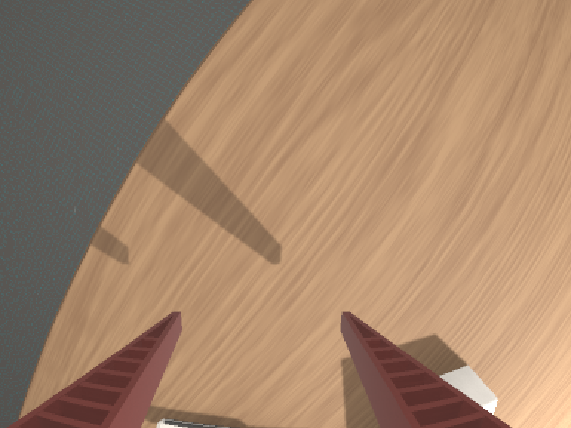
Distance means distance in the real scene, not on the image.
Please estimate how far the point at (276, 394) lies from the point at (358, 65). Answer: 203 mm
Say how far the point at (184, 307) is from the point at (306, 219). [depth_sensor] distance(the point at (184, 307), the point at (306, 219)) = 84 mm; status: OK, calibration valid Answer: 84 mm
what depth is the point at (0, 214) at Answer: 840 mm
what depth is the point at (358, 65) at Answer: 159 mm
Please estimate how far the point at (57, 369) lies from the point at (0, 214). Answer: 1068 mm
